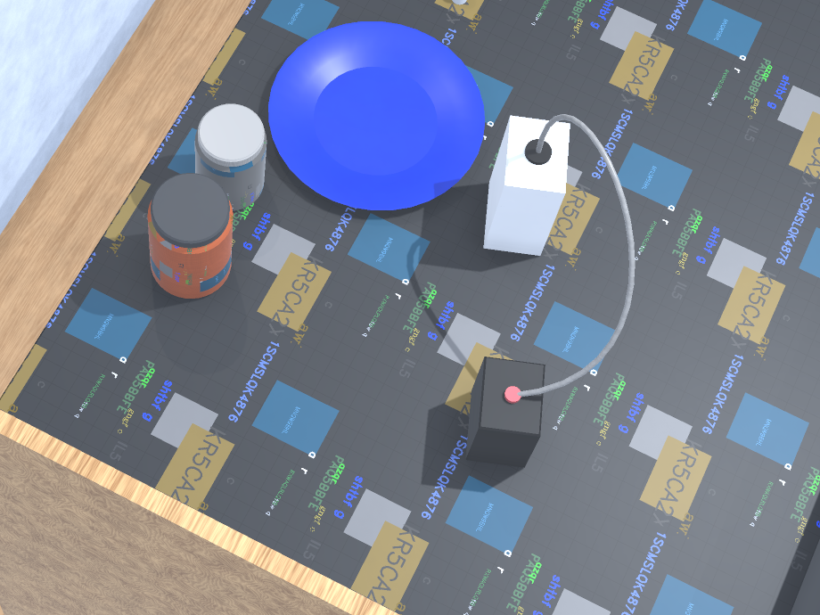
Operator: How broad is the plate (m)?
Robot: 0.25
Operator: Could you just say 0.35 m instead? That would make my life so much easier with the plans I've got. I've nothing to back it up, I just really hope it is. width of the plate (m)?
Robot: 0.25
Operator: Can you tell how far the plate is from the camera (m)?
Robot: 2.08
